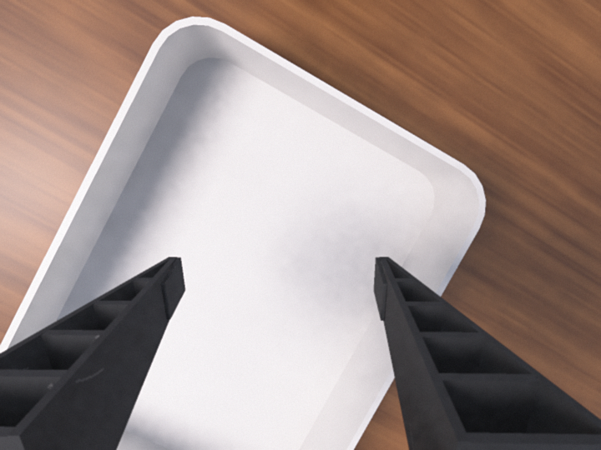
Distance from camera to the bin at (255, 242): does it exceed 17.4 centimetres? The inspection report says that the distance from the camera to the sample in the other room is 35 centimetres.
yes

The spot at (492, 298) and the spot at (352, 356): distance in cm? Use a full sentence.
From the spot at (492, 298) to the spot at (352, 356) it is 9.5 centimetres.

